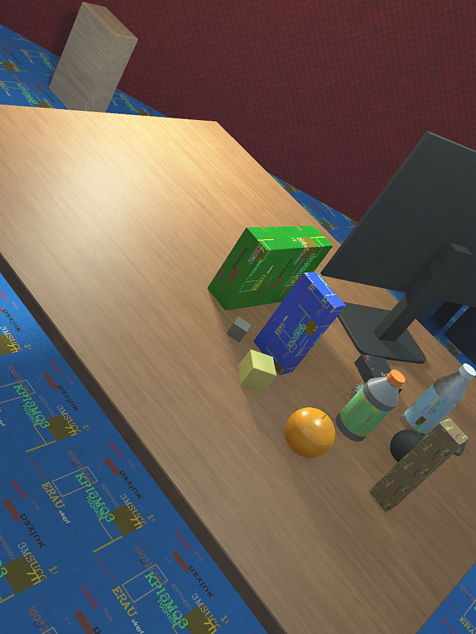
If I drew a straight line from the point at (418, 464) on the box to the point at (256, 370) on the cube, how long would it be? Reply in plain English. The segment joining the point at (418, 464) on the box and the point at (256, 370) on the cube has a length of 12.1 inches.
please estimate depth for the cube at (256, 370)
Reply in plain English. The camera is separated from the cube at (256, 370) by 48 inches.
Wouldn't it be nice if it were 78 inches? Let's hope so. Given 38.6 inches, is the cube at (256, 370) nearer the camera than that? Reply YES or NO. NO
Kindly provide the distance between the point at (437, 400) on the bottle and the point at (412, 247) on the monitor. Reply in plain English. Measured in 3D, the distance from the point at (437, 400) on the bottle to the point at (412, 247) on the monitor is 12.4 inches.
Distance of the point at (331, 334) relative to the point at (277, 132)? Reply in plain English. A string stretched from the point at (277, 132) to the point at (331, 334) would measure 103.7 inches.
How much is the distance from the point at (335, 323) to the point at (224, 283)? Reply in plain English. The point at (335, 323) and the point at (224, 283) are 12.6 inches apart.
